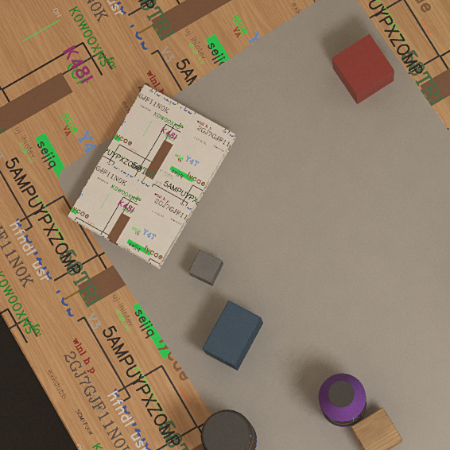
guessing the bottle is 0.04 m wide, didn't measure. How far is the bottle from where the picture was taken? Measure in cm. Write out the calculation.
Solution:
Physical span: about 5.5 cm
Edge pixels: (319, 400), (366, 400)
Span in the image = 366 - 319 = 47 px
Focal length: about 2140 px
Distance = focal length * physical span / span in the image = 2140 * 5.5 / 47 = 250.4 cm
